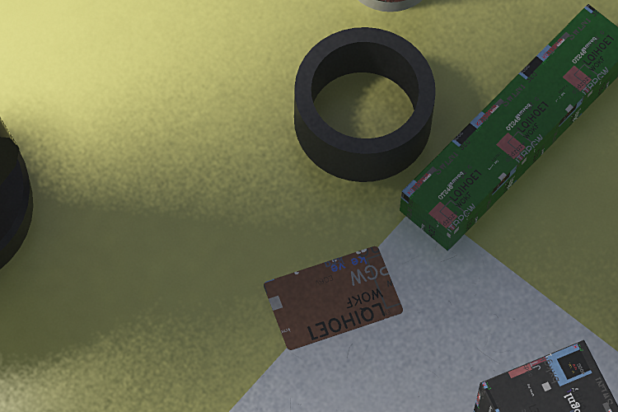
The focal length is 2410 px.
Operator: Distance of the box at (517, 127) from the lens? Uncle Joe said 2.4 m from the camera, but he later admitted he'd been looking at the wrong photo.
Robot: 1.7 m
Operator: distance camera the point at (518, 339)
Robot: 1.67 m
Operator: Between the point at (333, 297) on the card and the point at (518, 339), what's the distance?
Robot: 0.13 m
